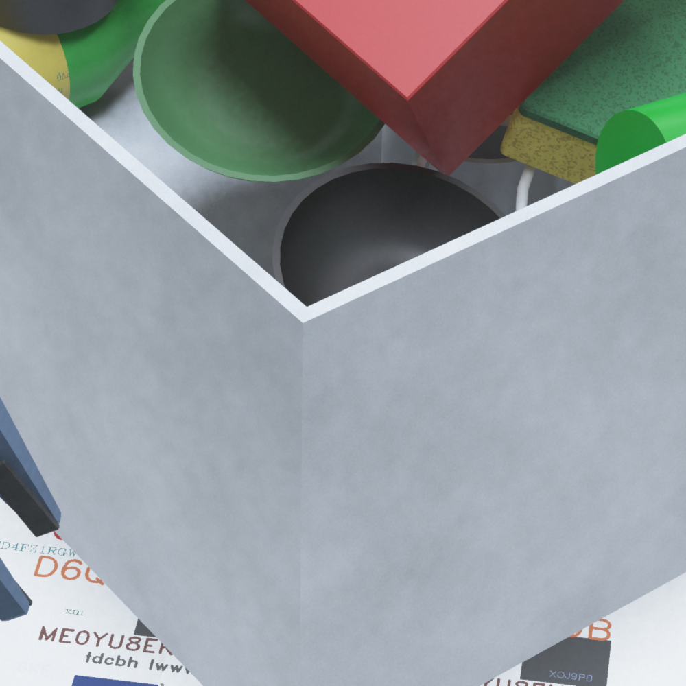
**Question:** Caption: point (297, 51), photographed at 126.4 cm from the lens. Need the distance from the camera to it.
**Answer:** 126.4 cm

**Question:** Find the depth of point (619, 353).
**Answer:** 105 cm

